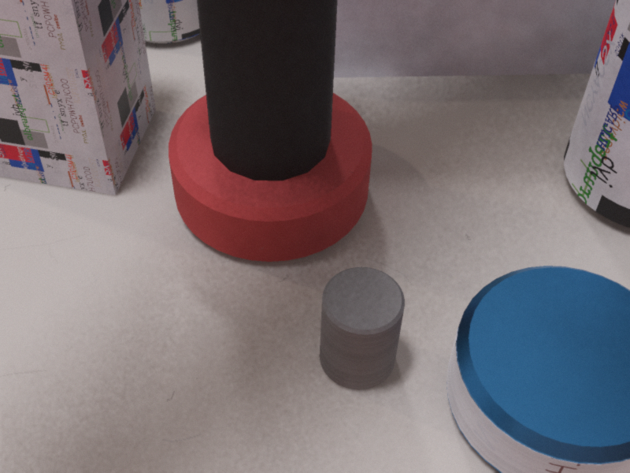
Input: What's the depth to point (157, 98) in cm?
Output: Estimated at 45.8 cm.
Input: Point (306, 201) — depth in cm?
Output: Looks like 36.7 cm.
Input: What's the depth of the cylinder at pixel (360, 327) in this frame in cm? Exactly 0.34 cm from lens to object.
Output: About 31.8 cm, going by the photo. Is 0.34 cm a typo?
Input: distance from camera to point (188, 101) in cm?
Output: I'd say 45.7 cm.
